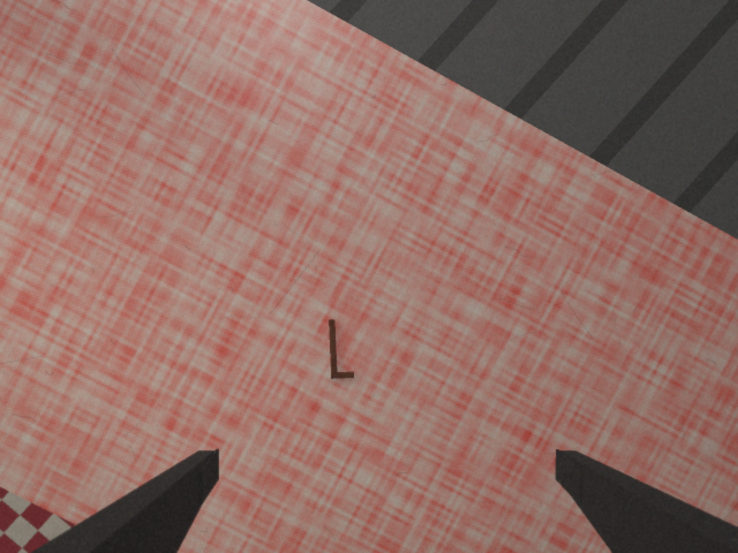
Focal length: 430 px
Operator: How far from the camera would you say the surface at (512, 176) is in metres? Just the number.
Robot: 0.243
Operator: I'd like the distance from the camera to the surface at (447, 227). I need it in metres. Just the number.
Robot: 0.243
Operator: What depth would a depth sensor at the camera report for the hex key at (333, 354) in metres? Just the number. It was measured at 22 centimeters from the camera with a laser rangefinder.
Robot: 0.22
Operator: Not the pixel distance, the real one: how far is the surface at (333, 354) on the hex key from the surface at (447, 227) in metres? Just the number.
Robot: 0.087
